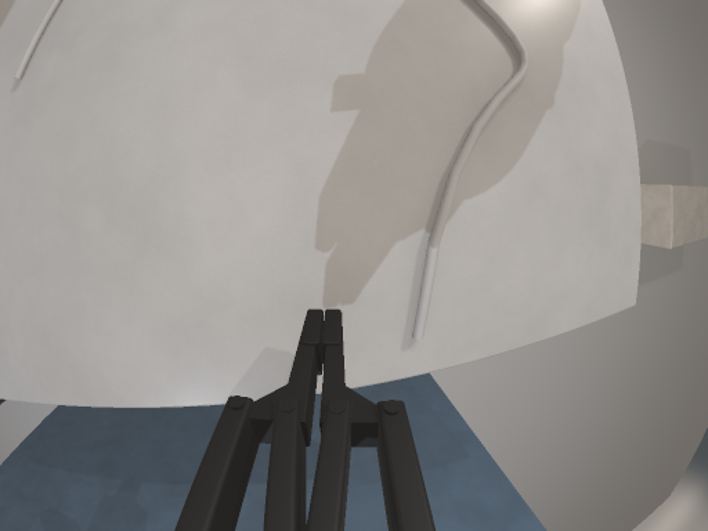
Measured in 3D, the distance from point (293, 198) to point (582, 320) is 0.19 m.
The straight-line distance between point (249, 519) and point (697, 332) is 2.86 m.
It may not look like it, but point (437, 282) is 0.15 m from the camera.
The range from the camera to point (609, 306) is 0.17 m.
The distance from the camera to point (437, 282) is 0.15 m.
